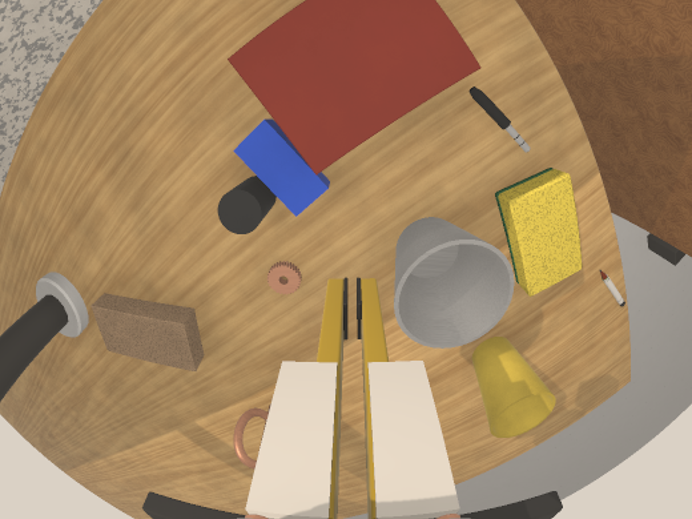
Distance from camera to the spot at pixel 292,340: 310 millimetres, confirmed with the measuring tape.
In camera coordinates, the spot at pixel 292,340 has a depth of 310 millimetres.
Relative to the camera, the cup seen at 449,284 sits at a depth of 260 millimetres.
